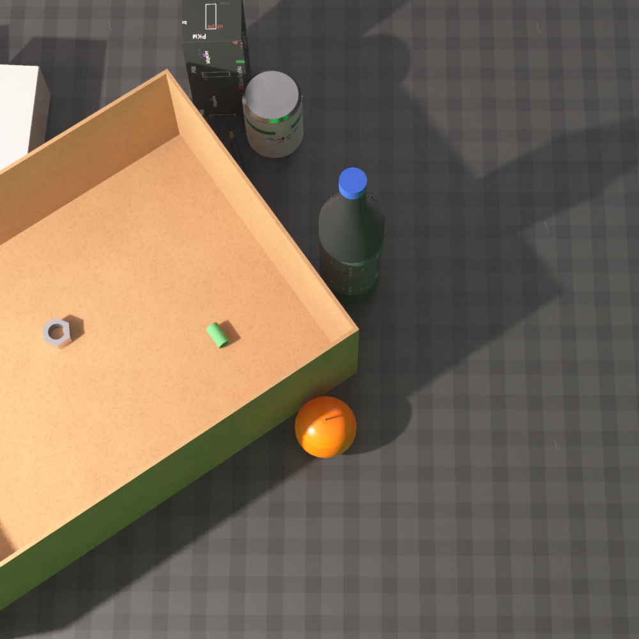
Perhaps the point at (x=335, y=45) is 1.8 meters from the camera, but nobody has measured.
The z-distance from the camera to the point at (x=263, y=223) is 1.8 meters.
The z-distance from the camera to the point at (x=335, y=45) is 2 meters.
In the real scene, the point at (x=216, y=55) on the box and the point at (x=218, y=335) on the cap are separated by 0.3 meters, point to point.
